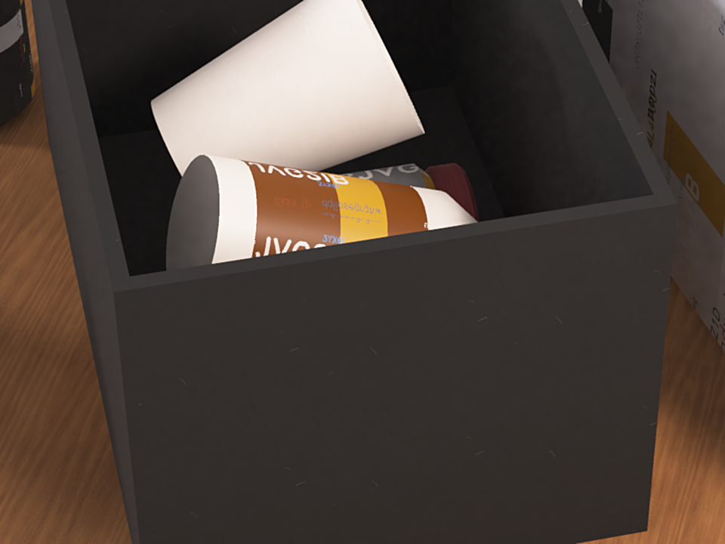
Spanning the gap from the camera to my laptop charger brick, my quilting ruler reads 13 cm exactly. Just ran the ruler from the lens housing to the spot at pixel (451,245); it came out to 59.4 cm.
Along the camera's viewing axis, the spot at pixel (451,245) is 59.4 cm out.
